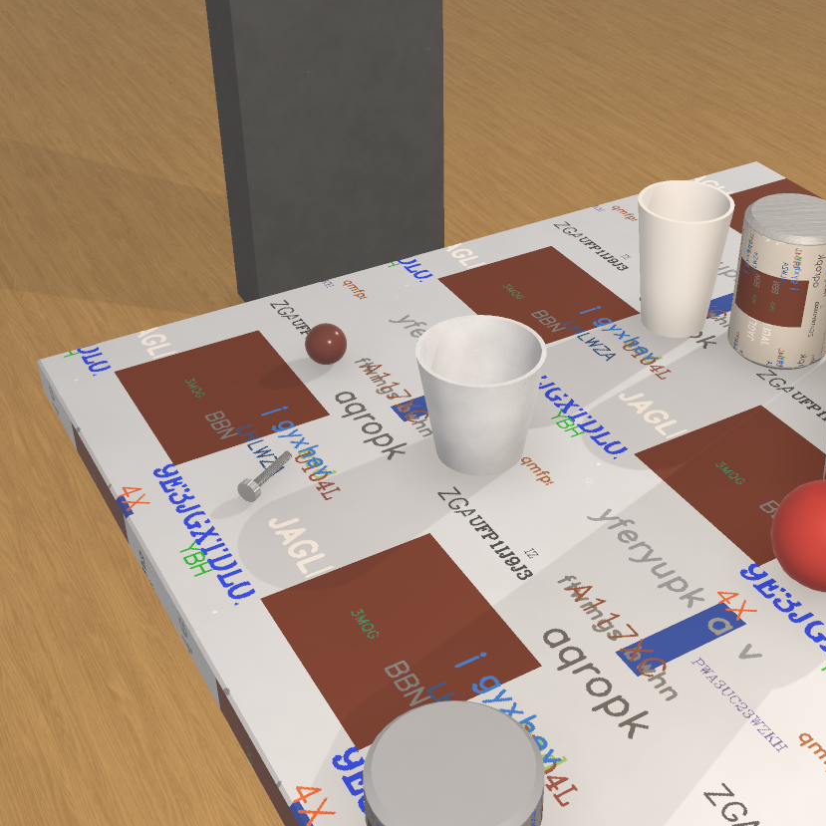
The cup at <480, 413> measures 7.2 centimeters across.
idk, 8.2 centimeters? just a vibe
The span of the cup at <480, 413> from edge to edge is 7.2 centimeters.
